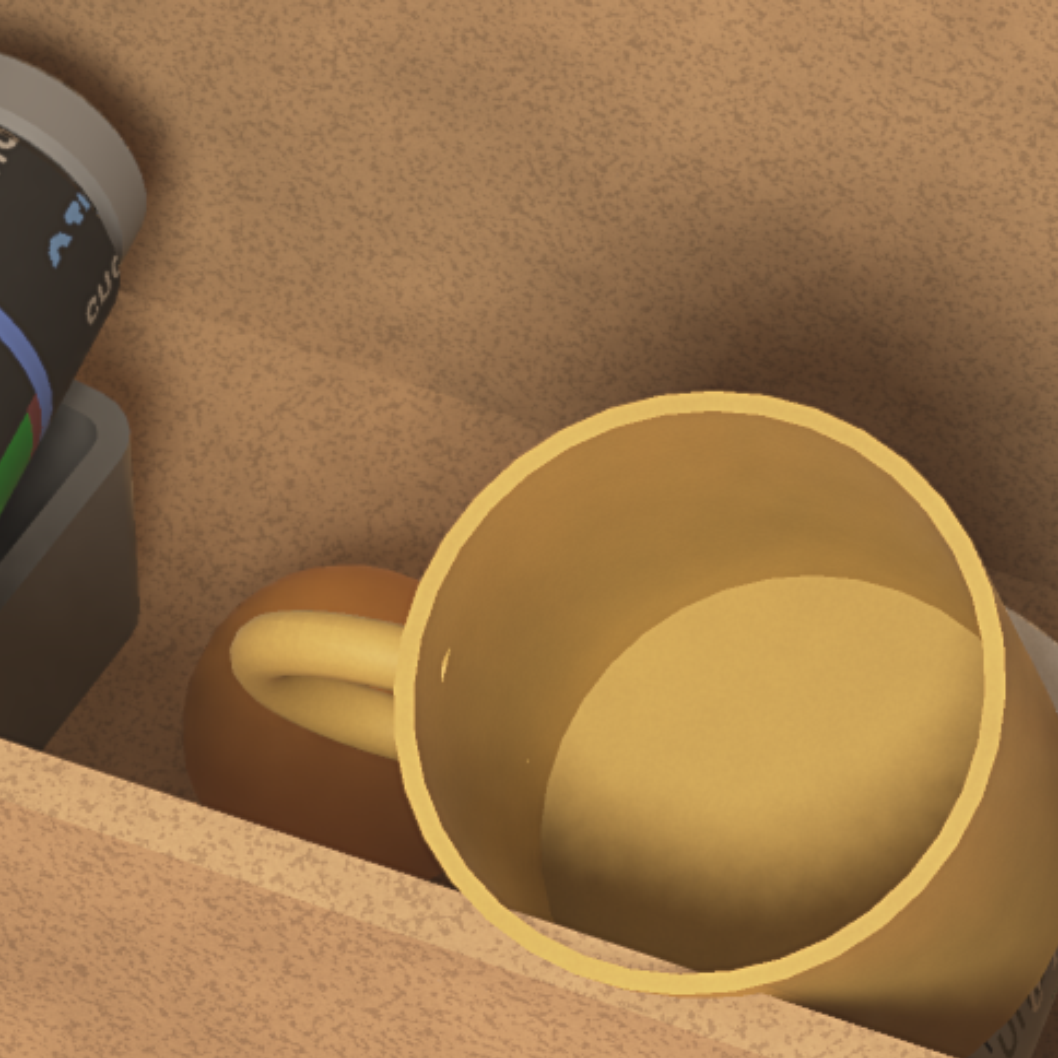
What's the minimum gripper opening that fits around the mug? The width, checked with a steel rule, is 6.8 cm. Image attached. 6.8 cm
